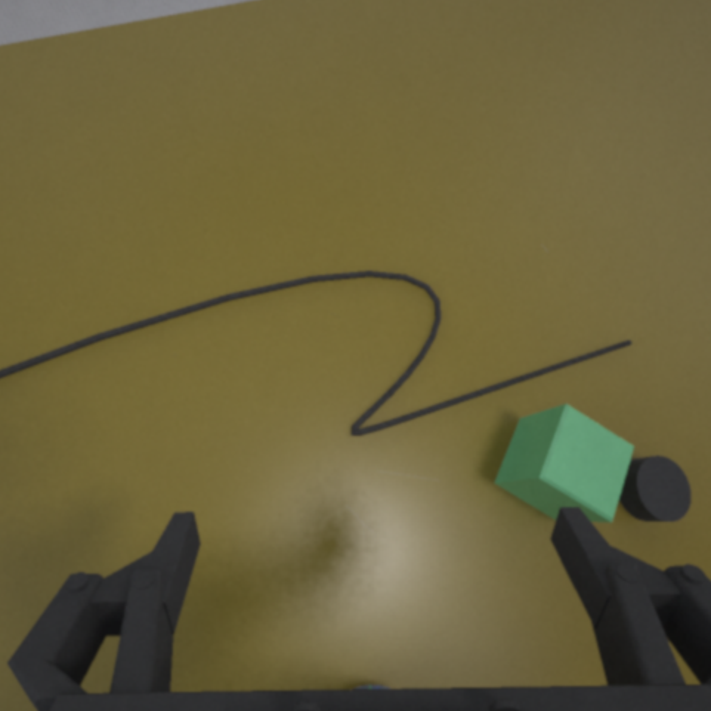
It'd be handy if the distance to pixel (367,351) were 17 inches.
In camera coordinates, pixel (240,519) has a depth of 8.7 inches.
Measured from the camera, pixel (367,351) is 10.5 inches away.
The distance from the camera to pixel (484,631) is 9.3 inches.
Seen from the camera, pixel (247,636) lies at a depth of 8.2 inches.
